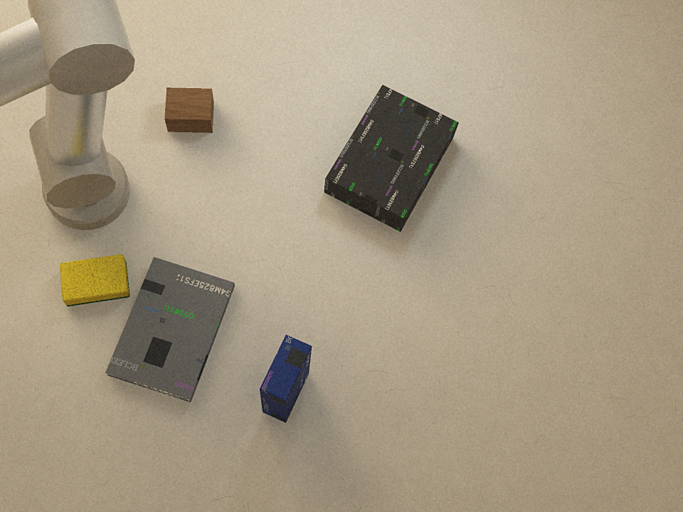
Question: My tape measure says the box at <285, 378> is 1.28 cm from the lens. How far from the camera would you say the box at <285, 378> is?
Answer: Roughly 1.28 m. The 1.28 cm figure must have the wrong number or unit.

